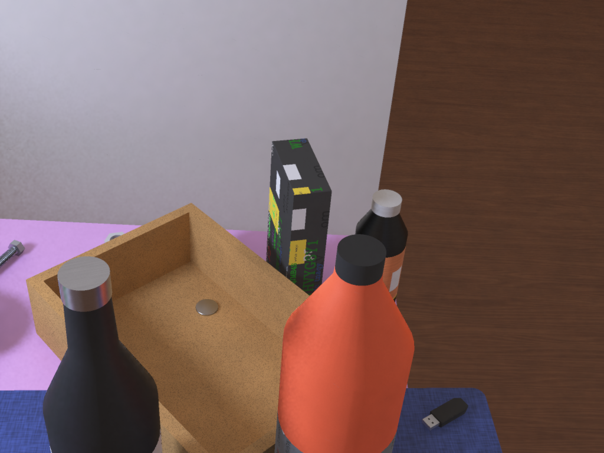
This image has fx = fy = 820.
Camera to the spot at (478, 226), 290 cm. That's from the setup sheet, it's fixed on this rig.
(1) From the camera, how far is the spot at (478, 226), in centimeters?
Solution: No need to estimate: it's 290 cm.
